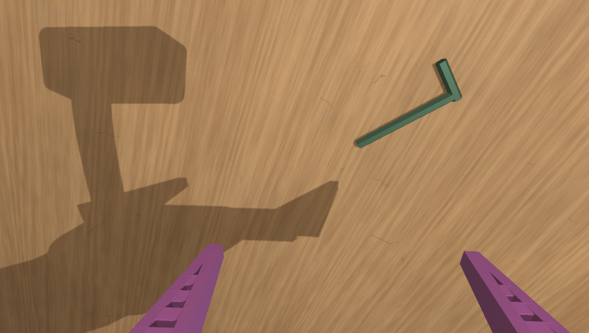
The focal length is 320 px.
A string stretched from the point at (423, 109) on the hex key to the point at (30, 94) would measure 22 cm.
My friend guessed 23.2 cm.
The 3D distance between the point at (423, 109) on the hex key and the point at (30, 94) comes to 22 cm.
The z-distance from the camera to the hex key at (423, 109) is 16.6 cm.
